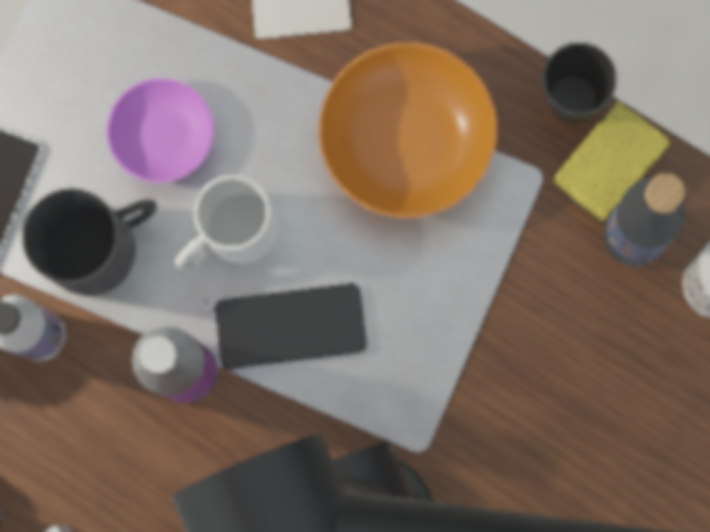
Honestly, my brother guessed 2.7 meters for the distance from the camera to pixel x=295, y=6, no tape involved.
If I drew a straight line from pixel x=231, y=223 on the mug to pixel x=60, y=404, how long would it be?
0.24 meters
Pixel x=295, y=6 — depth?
1.67 meters
